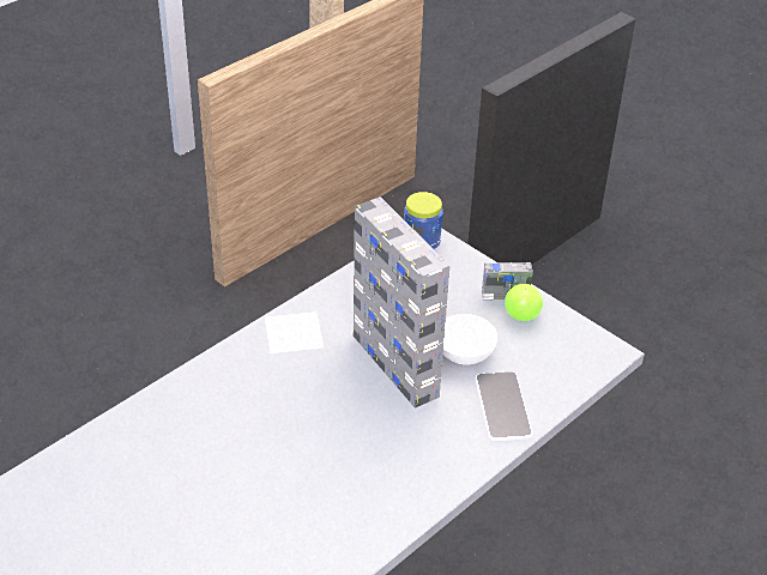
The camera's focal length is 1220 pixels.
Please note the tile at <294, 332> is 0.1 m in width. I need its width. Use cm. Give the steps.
Physical span ≈ 10.0 cm (from the question)
So the width is 10.0 cm.
